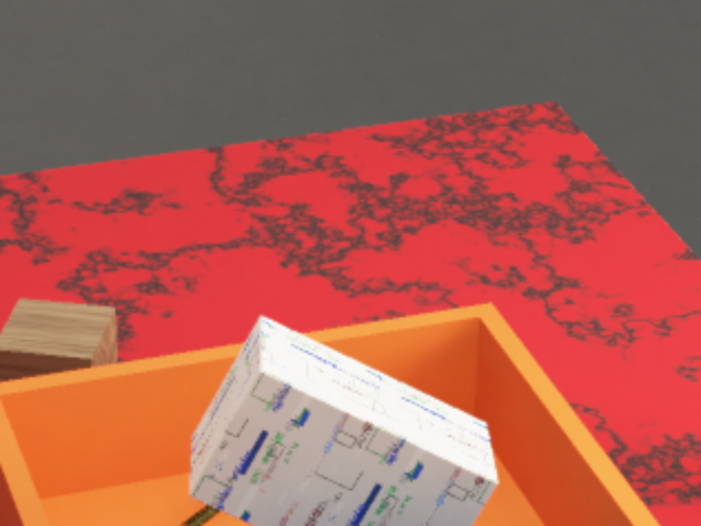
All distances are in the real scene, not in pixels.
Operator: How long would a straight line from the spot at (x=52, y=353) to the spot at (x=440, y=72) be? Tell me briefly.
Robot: roughly 2.59 metres
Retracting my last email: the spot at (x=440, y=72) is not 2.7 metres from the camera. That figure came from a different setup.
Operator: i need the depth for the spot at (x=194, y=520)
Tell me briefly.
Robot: Around 1.29 metres.
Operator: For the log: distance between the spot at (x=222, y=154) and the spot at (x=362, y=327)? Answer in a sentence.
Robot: That's roughly 0.38 metres.
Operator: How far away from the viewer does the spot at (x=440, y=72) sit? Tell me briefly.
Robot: Estimated at 3.89 metres.
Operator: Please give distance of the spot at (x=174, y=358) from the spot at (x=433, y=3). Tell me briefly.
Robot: 2.87 metres or so.
